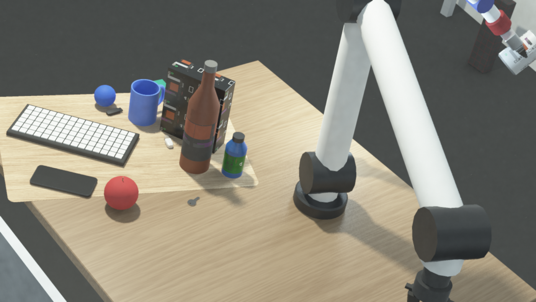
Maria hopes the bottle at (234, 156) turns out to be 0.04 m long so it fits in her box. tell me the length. Roughly 0.12 m.
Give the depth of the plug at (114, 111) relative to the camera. Roughly 2.51 m.
